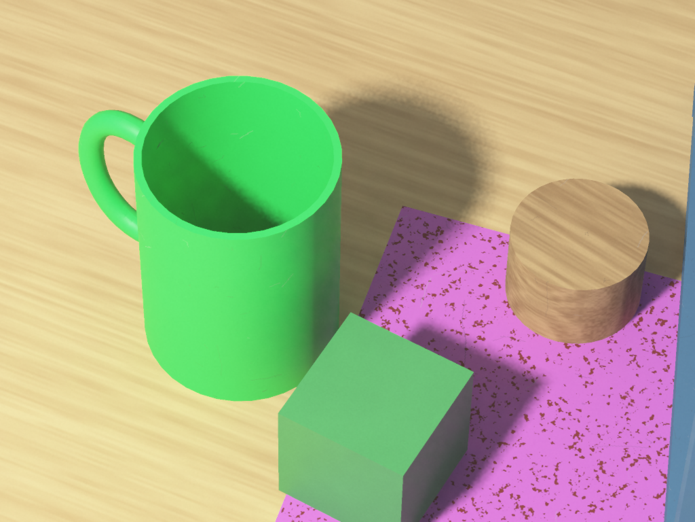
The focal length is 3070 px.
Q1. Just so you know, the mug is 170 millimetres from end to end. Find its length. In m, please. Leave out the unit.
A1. 0.17

